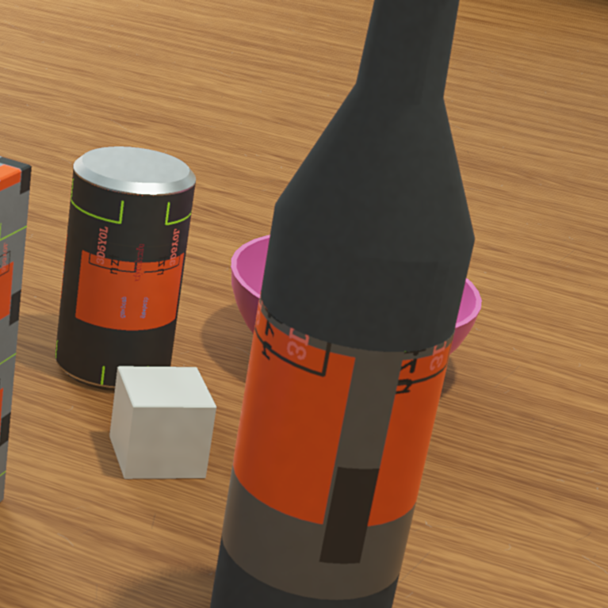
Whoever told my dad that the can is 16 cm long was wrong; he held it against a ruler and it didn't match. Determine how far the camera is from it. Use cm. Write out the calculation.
True size: about 13.2 cm
Edge pixels: (112, 390), (137, 148)
Size in the image = sqrt((137 - 112)^2 + (390 - 148)^2) = 243 px
Focal length: about 1440 px
Distance from the camera = focal length * true size / size in the image = 1440 * 13.2 / 243 = 78.2 cm
